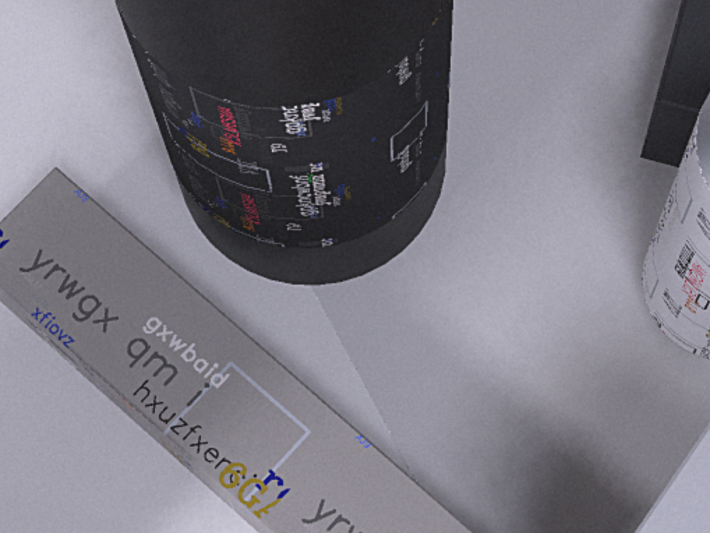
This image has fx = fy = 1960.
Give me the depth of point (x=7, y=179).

The distance from the camera to point (x=7, y=179) is 64.7 cm.

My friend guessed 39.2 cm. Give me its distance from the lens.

Point (x=7, y=179) is at a depth of 64.7 cm.

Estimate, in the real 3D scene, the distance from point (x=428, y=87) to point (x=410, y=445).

The segment joining point (x=428, y=87) and point (x=410, y=445) has a length of 13.8 cm.

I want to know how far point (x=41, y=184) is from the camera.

Point (x=41, y=184) has a depth from the camera of 59.8 cm.

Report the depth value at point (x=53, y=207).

The scene depth at point (x=53, y=207) is 59.6 cm.

